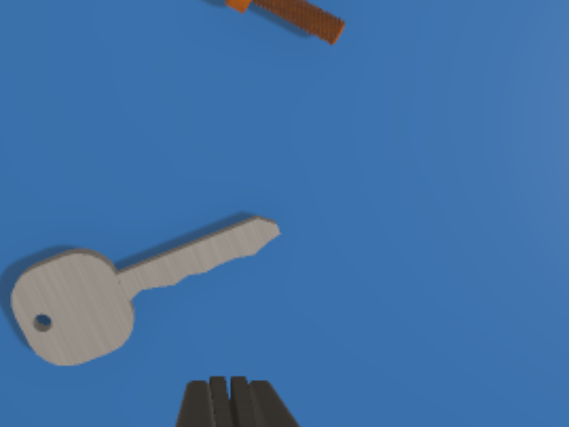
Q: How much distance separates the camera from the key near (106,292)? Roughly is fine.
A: about 16cm
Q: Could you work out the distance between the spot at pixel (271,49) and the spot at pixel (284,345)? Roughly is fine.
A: about 6cm
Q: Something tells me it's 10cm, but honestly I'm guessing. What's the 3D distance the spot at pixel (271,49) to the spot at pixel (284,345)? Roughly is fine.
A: about 6cm
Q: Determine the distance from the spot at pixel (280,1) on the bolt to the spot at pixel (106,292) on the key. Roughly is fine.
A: about 7cm
